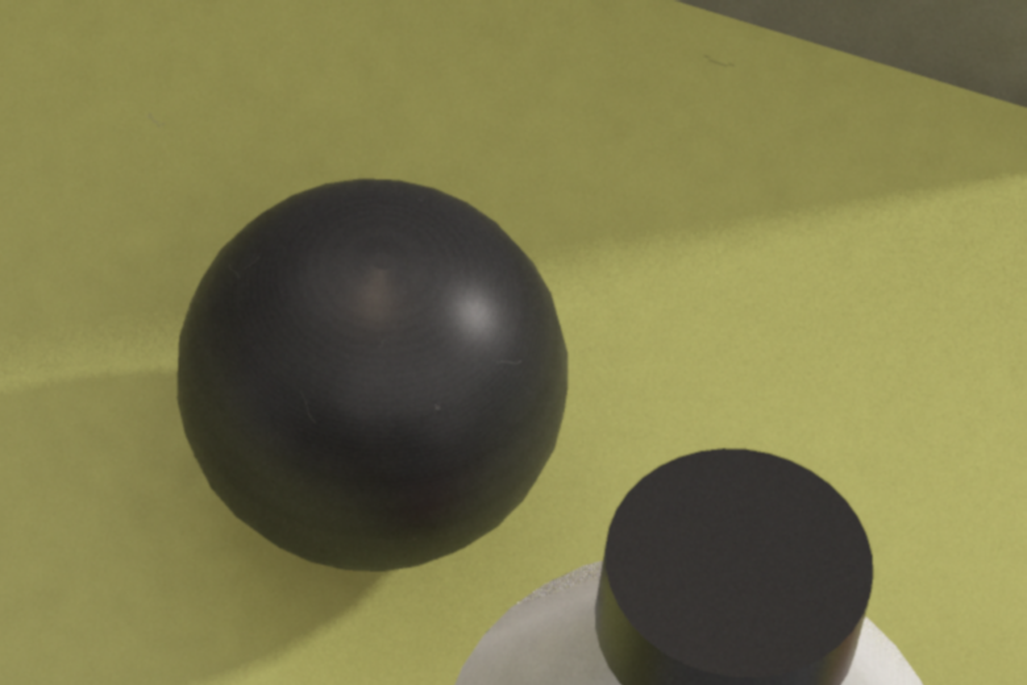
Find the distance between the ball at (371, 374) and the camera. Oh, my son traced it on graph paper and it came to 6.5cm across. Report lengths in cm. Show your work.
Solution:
Physical size ≈ 6.5 cm (given)
Edges: (178, 374), (566, 374)
Apparent size = 566 - 178 = 388 px
Focal length ≈ 4790 px
Depth = focal length × physical size / apparent size = 4790 × 6.5 / 388 = 80.2 cm
